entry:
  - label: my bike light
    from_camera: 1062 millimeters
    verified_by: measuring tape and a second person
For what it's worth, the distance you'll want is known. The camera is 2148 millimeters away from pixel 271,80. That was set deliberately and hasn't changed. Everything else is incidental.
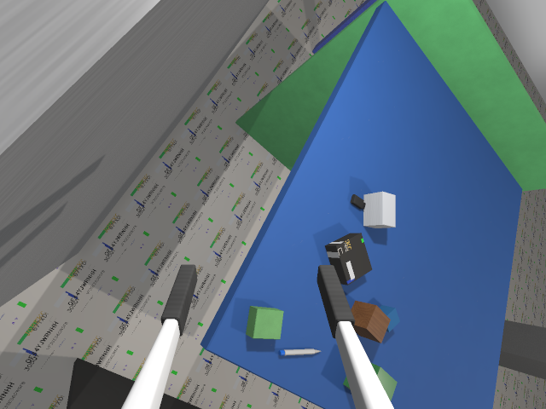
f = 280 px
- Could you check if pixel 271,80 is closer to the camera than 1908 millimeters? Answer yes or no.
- No.
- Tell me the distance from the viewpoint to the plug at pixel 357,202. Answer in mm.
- The distance between the lens and the plug at pixel 357,202 is 778 millimeters.
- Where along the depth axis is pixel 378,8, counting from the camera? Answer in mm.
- The z-distance from the camera to pixel 378,8 is 996 millimeters.
